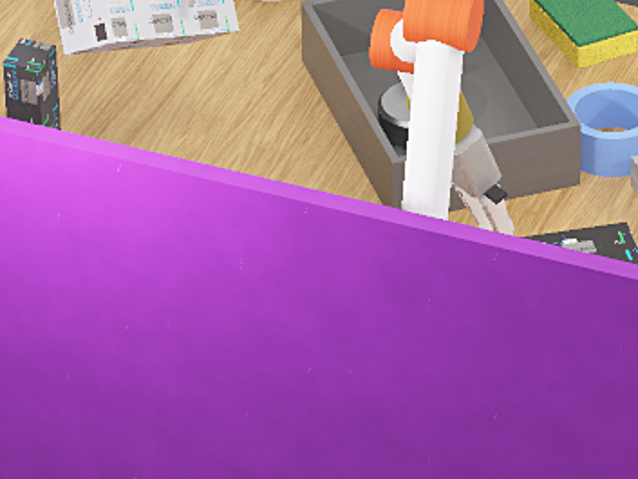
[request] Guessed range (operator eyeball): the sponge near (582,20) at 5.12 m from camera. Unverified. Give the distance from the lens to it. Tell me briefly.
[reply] Somewhere near 5.14 m.
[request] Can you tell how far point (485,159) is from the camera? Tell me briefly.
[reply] Its depth is about 4.6 m.
